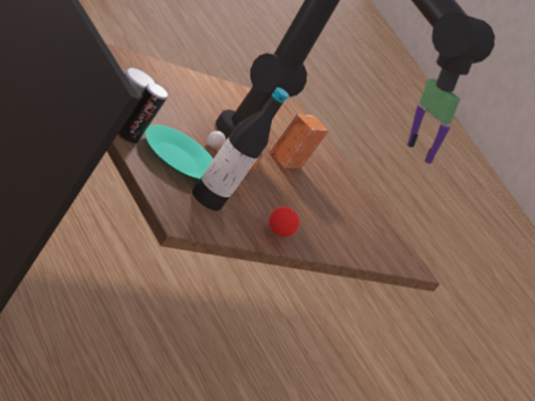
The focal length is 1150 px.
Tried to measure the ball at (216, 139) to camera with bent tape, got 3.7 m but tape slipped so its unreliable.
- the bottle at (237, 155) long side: 0.31 m
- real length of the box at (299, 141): 0.14 m
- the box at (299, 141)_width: 0.09 m
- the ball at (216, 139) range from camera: 2.72 m
